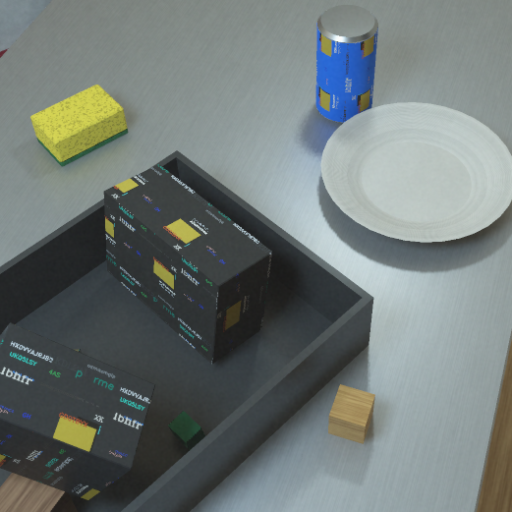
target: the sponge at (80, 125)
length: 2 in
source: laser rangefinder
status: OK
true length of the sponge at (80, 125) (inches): 2
